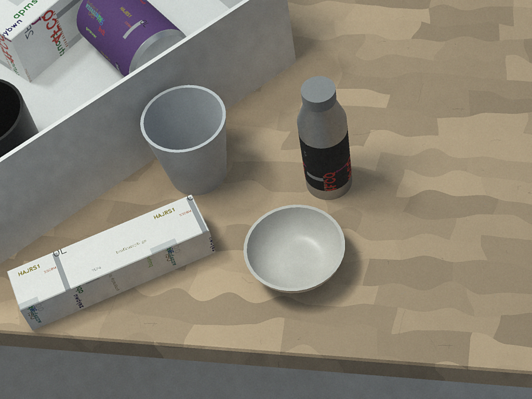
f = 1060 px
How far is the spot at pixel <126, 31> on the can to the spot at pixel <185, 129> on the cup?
Roughly 121 mm.
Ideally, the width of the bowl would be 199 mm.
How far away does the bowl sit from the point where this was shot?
977 mm or so.
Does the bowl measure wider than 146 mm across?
no
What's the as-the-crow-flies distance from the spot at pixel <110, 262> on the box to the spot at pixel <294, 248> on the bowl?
Approximately 167 mm.
